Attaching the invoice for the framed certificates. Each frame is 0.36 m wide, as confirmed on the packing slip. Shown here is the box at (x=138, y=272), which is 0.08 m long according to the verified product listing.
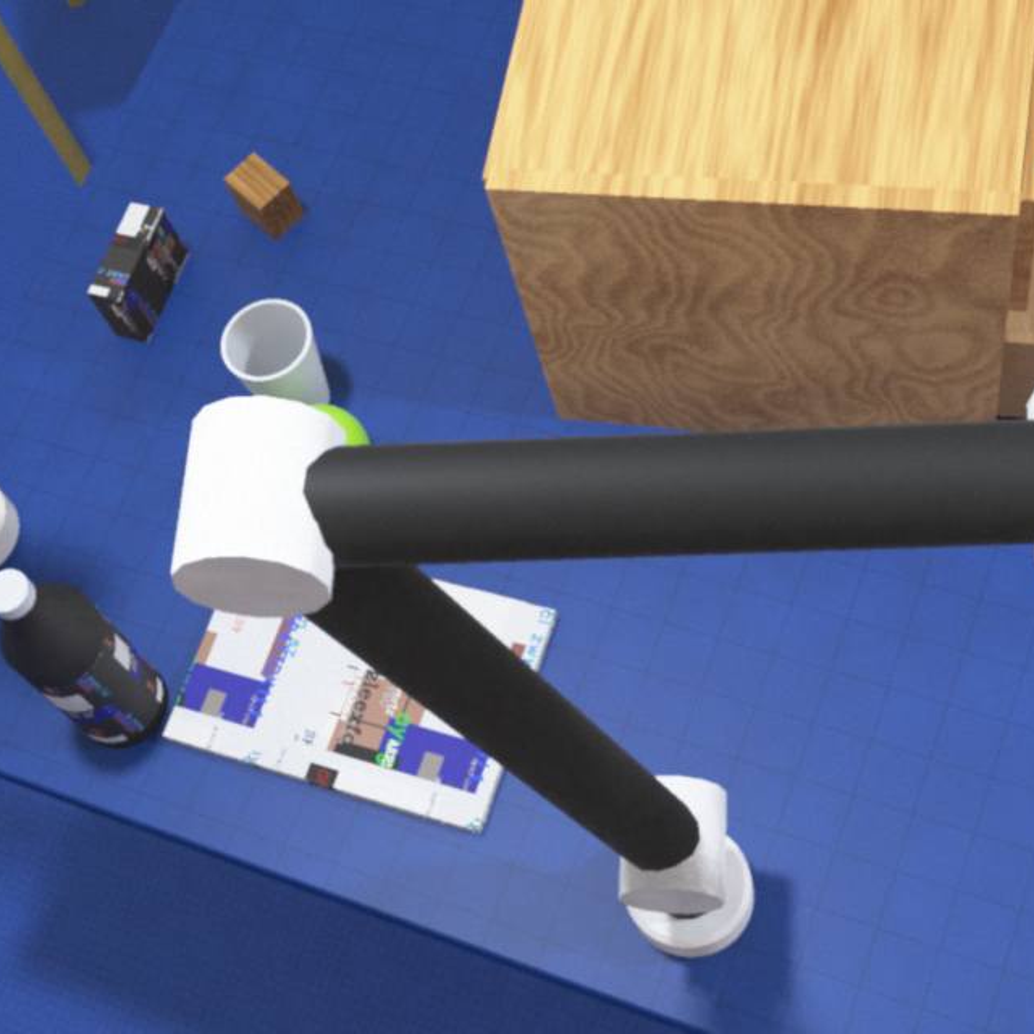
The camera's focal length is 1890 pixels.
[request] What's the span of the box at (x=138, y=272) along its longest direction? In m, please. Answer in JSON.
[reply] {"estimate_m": 0.08}
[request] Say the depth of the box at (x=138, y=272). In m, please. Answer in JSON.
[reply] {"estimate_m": 1.2}
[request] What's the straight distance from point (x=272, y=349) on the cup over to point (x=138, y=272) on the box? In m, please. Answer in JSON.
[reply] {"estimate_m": 0.11}
